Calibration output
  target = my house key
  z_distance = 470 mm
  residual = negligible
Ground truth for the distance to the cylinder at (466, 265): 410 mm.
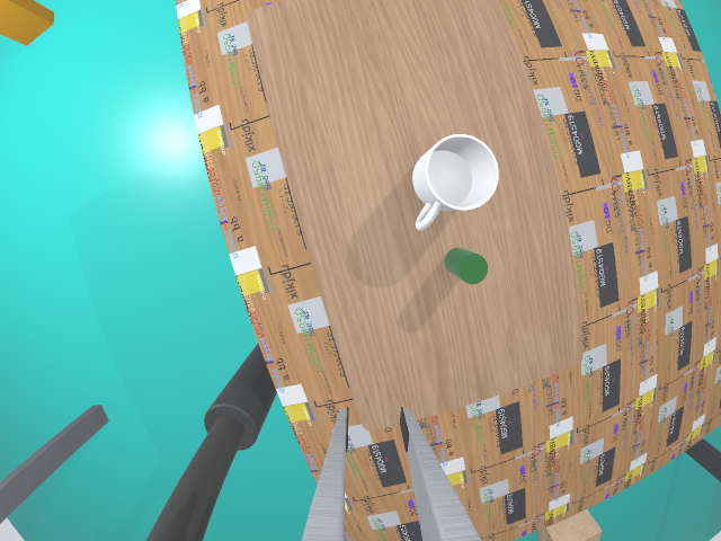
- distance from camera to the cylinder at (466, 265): 410 mm
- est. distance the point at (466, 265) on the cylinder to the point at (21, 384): 2700 mm
